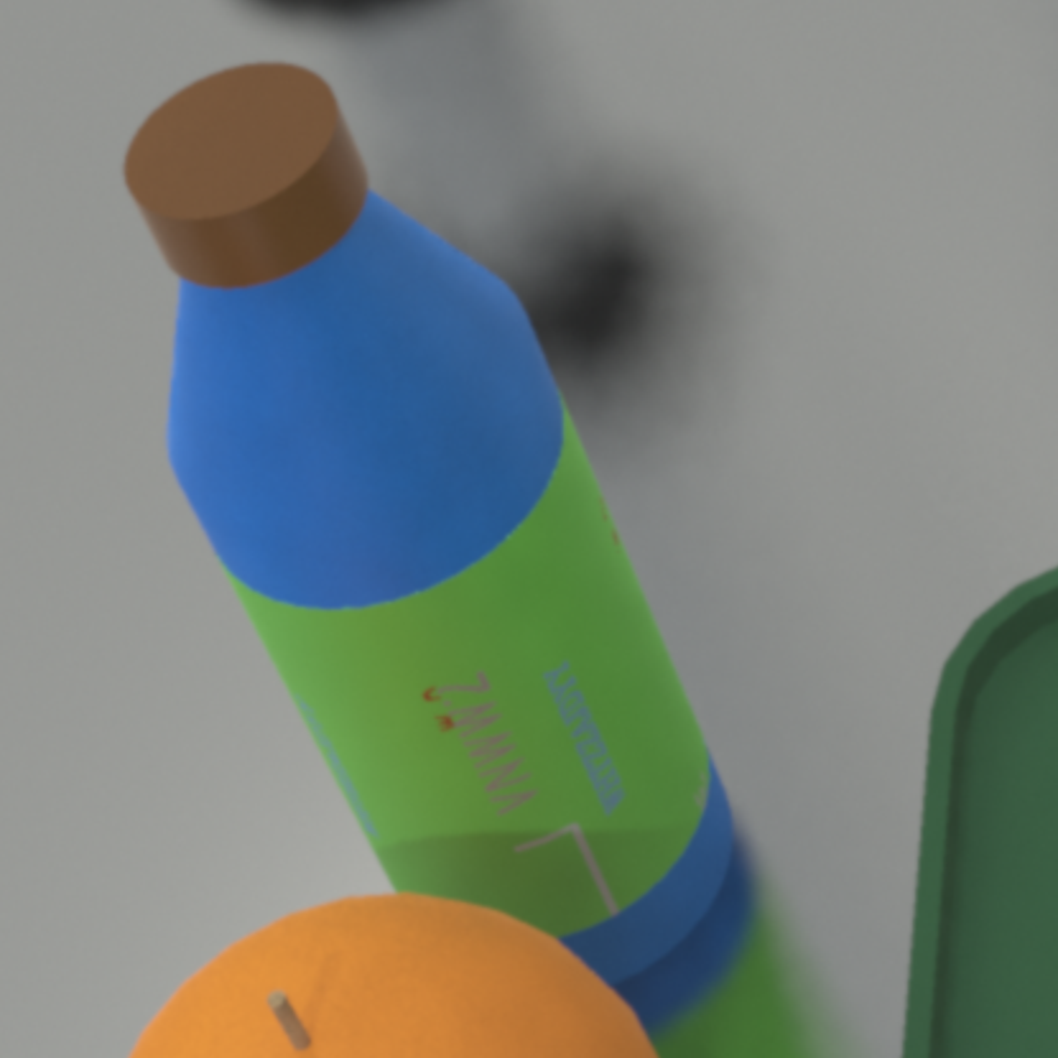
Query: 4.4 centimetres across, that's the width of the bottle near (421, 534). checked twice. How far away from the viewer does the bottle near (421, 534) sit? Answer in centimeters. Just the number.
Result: 42
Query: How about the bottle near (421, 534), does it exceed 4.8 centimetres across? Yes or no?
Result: No.
